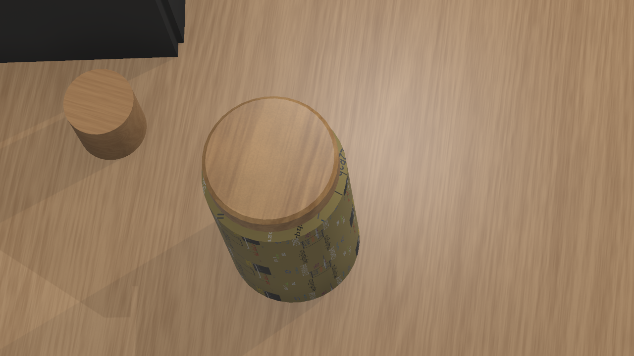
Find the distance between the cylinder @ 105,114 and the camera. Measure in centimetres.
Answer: Around 88.3 centimeters.
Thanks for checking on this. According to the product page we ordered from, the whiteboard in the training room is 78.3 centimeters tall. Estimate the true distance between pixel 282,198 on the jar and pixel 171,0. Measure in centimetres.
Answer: Around 19.2 centimeters.
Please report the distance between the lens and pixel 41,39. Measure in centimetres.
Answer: Around 91.3 centimeters.
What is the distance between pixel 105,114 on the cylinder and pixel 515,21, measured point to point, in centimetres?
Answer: Around 24.4 centimeters.
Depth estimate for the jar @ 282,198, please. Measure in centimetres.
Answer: Around 75.6 centimeters.
